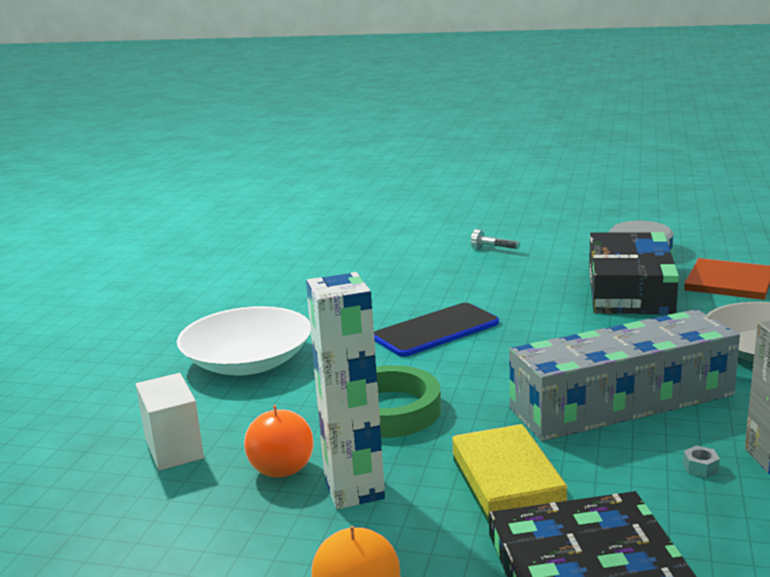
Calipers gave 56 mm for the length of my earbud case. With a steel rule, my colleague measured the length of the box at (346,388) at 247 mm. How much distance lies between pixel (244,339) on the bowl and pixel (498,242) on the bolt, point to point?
about 524 mm
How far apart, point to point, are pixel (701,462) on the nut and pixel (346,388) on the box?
about 388 mm
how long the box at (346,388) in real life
247 mm
